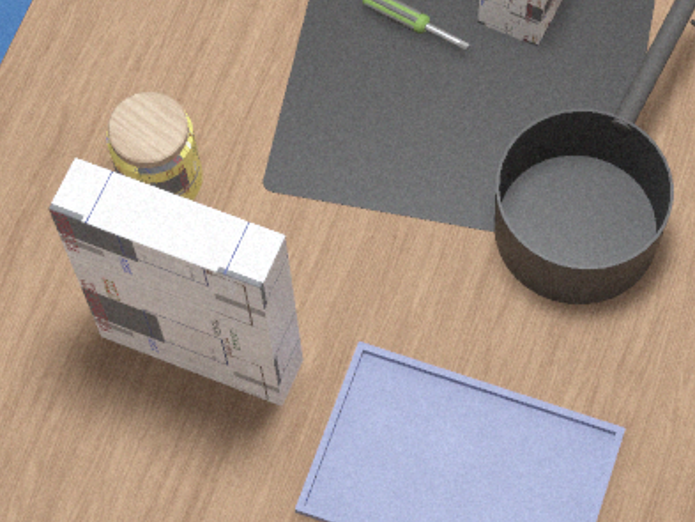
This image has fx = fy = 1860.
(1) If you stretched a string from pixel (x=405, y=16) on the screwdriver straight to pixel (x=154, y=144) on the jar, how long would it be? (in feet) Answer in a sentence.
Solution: I get 1.1 feet.
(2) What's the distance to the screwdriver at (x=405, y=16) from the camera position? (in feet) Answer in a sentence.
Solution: I'd estimate 6.4 feet.
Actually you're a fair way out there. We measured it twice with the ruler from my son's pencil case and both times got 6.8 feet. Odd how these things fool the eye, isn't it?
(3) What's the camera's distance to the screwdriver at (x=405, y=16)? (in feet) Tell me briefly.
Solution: Based on your figure, 6.8 feet.
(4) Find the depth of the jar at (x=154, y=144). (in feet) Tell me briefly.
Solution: 6.2 feet.
